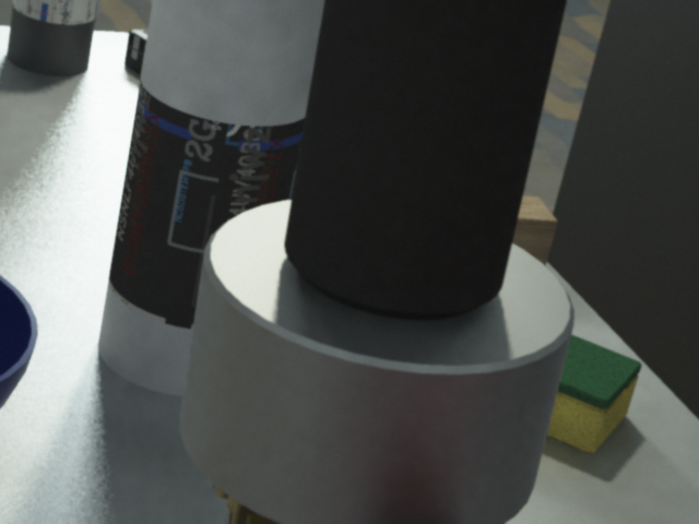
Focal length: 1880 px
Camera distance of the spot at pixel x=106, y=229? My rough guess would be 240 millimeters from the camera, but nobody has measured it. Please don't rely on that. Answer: 1138 millimeters
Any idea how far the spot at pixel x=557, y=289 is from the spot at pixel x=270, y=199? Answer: 586 millimeters
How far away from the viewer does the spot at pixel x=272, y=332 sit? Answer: 331 millimeters
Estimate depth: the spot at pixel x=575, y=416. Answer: 1004 millimeters
